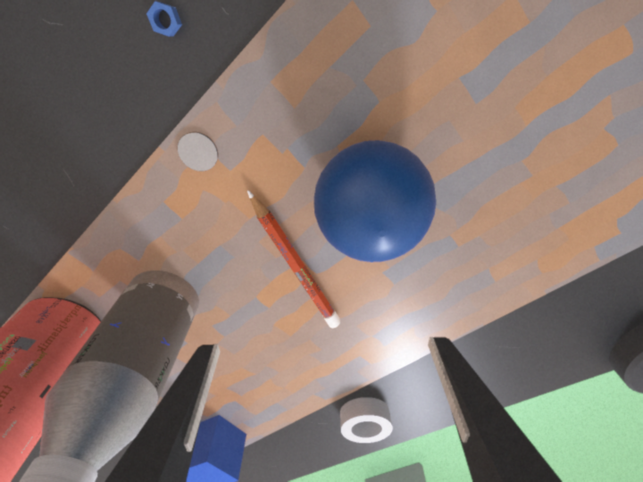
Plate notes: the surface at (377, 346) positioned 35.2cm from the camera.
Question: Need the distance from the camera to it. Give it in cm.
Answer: Using the given value, 35.2 centimetres.

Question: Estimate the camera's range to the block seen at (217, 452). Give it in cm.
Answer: 39.3 centimetres.

